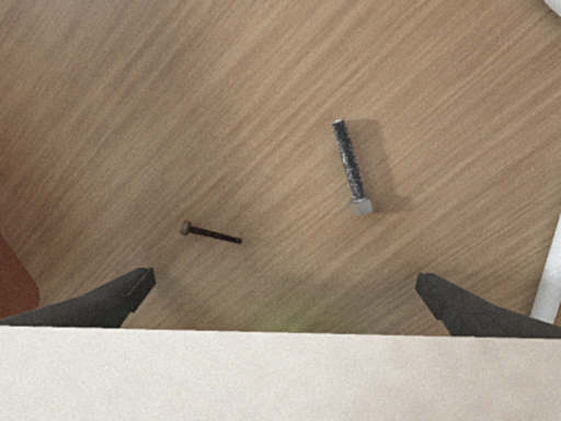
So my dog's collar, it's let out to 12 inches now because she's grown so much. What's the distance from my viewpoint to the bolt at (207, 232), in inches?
3.9 inches
